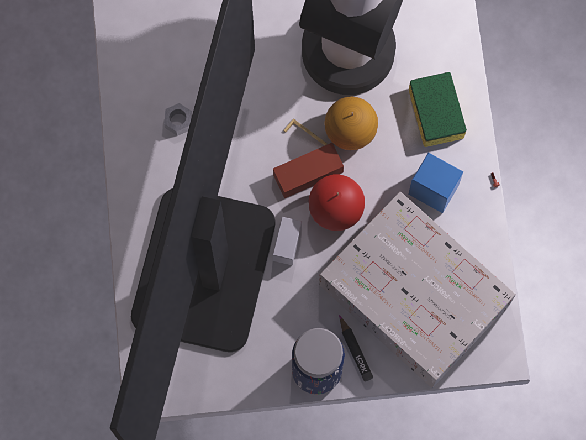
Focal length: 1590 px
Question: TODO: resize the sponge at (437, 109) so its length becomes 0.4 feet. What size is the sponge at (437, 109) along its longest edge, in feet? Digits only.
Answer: 0.3

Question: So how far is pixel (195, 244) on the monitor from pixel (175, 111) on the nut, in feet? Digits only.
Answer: 1.2

